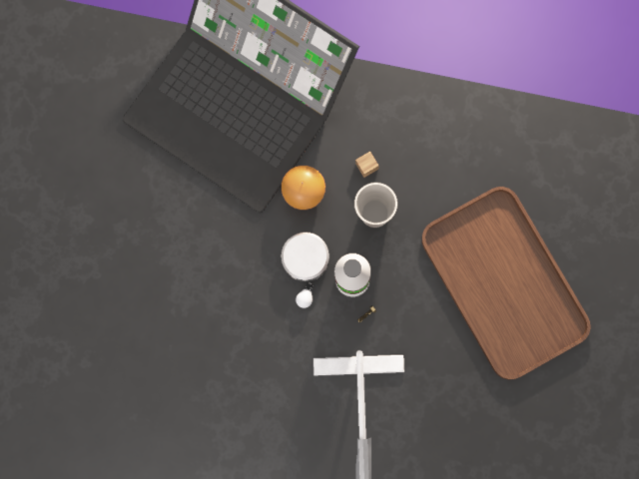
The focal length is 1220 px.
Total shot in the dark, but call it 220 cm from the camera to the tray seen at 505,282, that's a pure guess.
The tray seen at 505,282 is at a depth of 218 cm.
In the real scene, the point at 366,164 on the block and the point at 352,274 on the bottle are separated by 26 cm, point to point.
